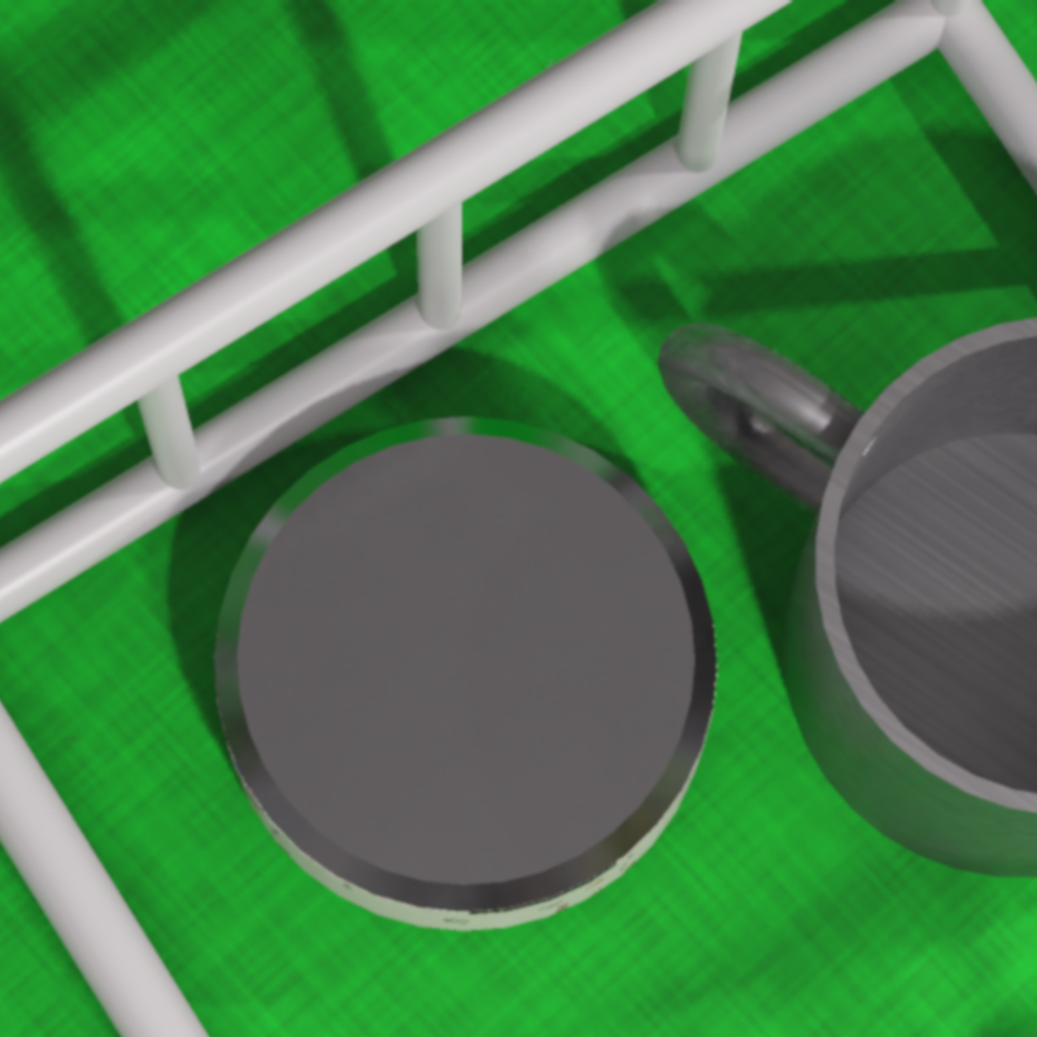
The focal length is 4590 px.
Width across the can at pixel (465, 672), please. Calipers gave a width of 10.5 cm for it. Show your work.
Real span = 10.5 cm (your figure)
No estimate is needed, so the answer is 10.5 cm.
